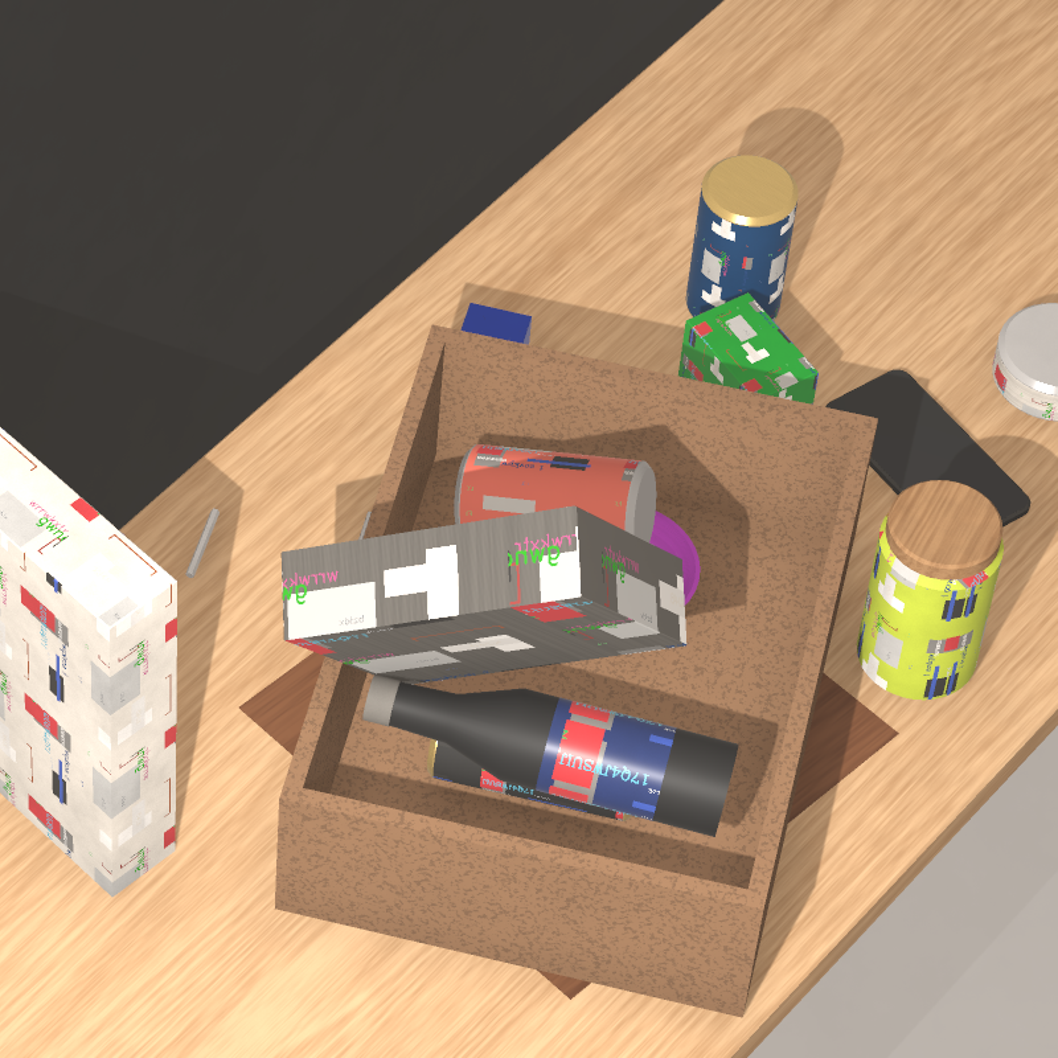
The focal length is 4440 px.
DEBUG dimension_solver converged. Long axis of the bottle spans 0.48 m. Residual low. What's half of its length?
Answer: 0.24 m.
